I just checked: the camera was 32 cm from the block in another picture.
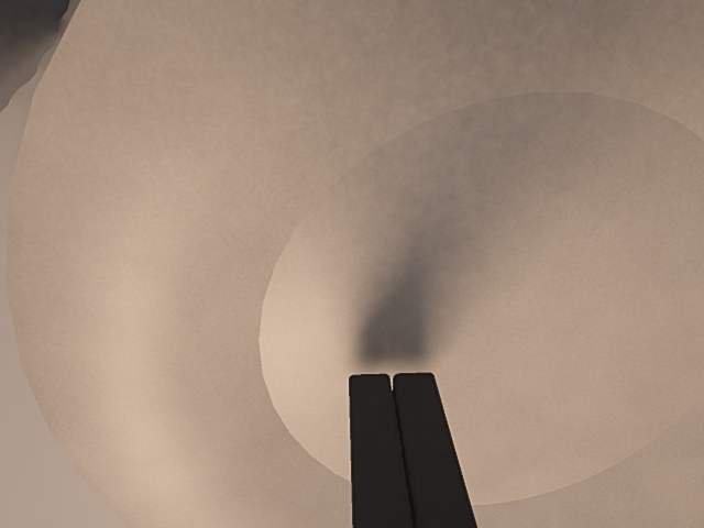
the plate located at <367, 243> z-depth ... 9 cm
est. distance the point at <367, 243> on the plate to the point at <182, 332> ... 5 cm
